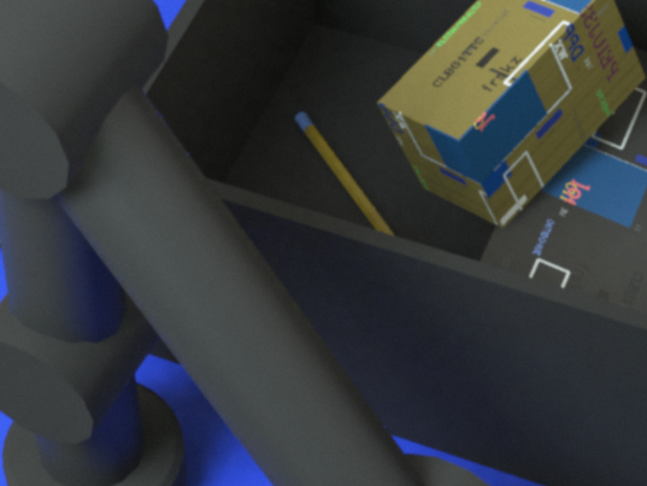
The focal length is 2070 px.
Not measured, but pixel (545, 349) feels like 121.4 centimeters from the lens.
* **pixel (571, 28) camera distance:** 115.3 centimeters
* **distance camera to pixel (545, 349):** 108.2 centimeters
